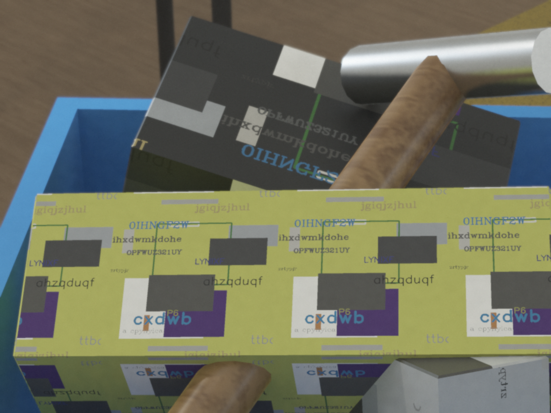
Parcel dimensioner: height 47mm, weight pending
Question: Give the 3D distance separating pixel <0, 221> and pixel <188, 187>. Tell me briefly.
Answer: Approximately 1834mm.

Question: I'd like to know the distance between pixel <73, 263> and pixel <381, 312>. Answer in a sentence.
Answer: It's about 122mm.

